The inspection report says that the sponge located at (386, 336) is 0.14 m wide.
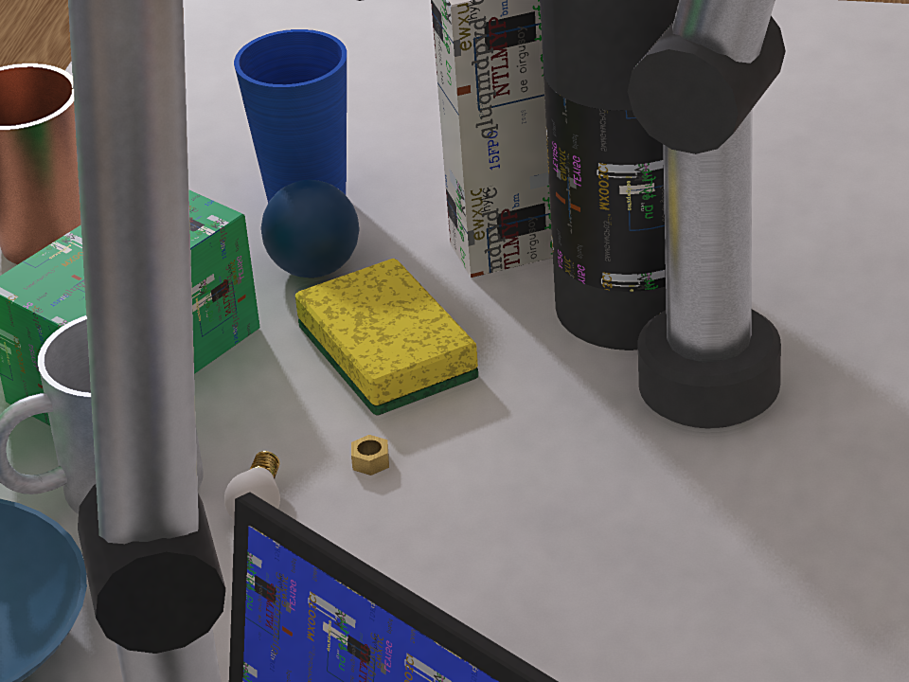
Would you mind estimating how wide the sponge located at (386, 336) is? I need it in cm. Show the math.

Physical size = 14.0 cm (from the question)
Answer: 14.0 cm
